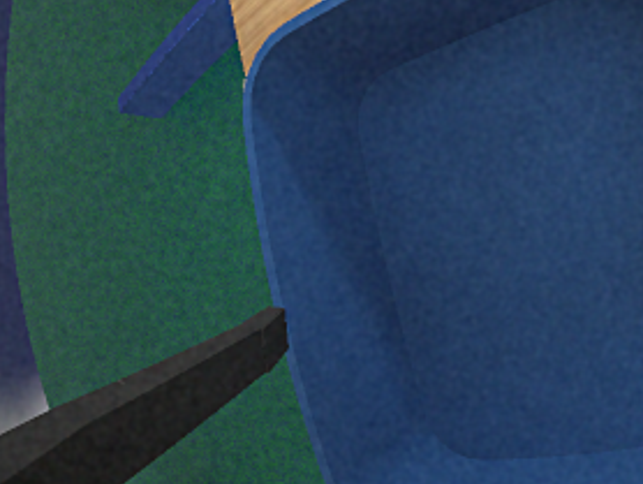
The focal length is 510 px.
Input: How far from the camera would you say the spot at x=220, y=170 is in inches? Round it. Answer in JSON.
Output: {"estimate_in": 69}
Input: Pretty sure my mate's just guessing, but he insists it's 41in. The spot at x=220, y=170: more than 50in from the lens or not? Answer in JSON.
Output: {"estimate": true}
